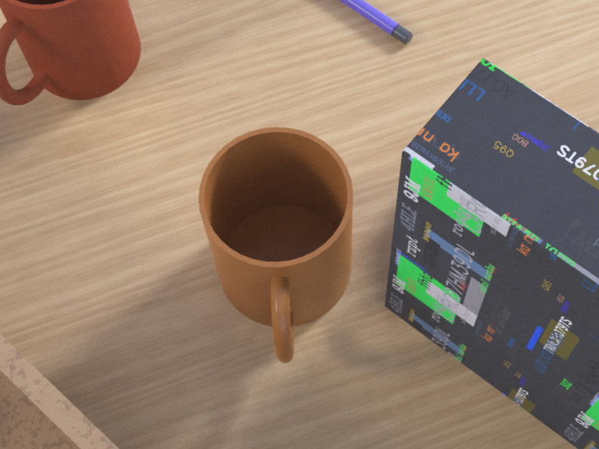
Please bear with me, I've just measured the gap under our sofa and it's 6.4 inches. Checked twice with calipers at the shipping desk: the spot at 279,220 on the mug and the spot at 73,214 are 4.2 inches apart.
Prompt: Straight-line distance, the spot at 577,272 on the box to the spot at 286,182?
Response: The direct distance between the spot at 577,272 on the box and the spot at 286,182 works out to 7.9 inches.

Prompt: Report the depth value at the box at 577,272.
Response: Relative to the camera, the box at 577,272 sits at a depth of 14.3 inches.

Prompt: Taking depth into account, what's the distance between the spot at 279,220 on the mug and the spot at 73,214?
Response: As the crow flies, the spot at 279,220 on the mug to the spot at 73,214 is 4.2 inches.

